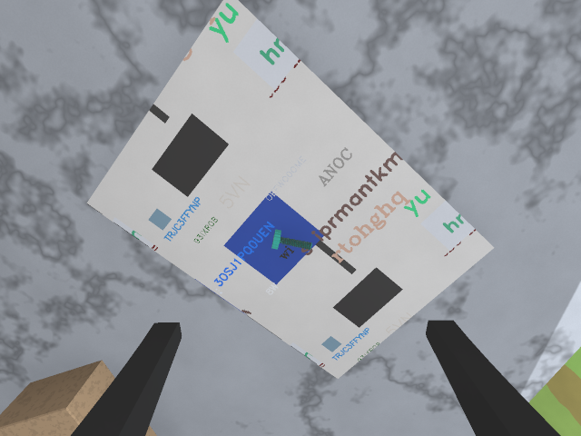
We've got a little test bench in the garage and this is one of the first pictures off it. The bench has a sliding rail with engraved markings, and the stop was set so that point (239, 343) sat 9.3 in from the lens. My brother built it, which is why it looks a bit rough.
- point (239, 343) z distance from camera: 9.3 in
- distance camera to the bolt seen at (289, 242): 7.5 in
